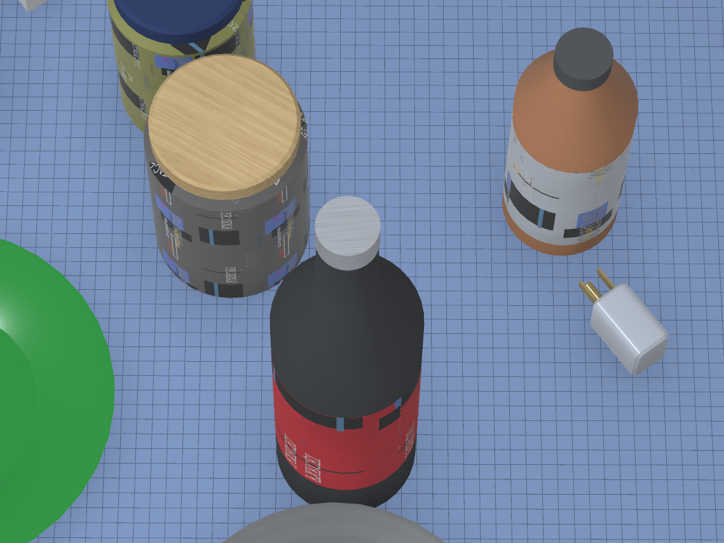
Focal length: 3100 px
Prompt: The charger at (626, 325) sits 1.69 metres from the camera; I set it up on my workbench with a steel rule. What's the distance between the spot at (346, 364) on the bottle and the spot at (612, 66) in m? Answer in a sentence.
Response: I get 0.24 metres.

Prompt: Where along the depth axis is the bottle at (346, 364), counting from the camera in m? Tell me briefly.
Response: Depth: 1.5 metres.

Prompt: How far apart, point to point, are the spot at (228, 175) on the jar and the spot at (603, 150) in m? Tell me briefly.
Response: Straight line: 0.2 metres.

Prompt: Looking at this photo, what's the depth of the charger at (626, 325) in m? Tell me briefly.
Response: 1.69 metres.

